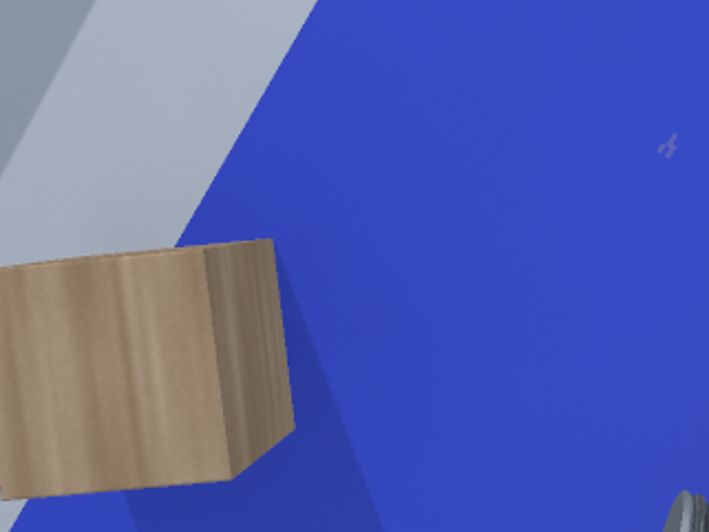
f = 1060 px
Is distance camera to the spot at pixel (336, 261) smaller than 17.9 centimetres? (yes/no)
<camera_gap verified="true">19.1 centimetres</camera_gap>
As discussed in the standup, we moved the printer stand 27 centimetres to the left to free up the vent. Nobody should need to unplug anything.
no
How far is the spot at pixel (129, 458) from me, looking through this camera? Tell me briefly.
16.5 centimetres from the camera.
